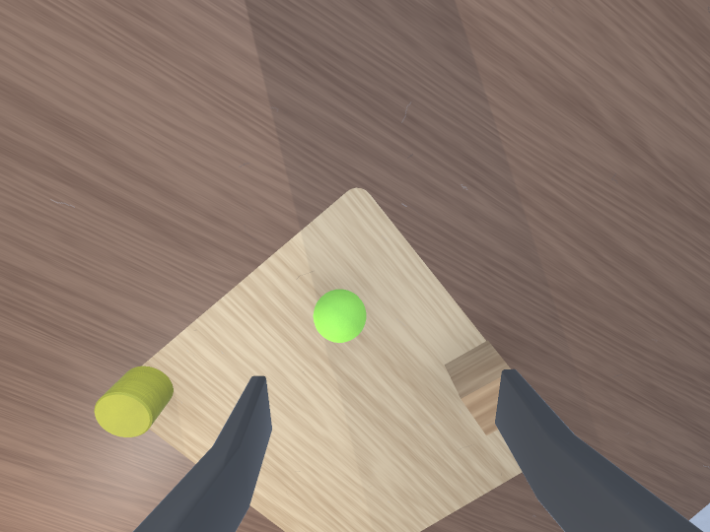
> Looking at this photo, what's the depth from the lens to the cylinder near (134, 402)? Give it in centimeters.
24.7 cm
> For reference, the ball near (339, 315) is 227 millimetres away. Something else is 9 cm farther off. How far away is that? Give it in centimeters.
31.7 cm
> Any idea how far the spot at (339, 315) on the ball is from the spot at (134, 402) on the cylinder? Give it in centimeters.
17.1 cm
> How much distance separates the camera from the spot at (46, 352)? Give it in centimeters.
27.2 cm
